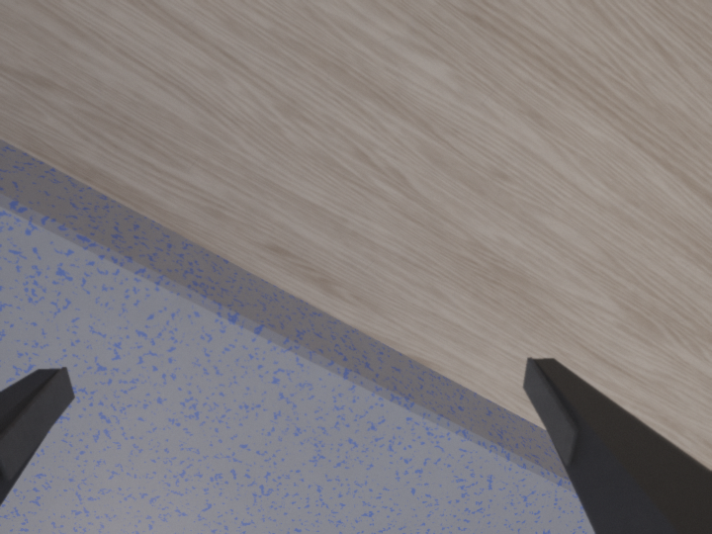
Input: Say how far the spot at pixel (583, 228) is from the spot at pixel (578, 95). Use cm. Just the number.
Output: 20.9
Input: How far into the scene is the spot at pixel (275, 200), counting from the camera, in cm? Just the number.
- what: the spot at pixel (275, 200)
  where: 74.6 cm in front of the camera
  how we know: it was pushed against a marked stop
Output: 74.6
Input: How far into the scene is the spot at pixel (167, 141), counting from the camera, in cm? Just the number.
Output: 70.4
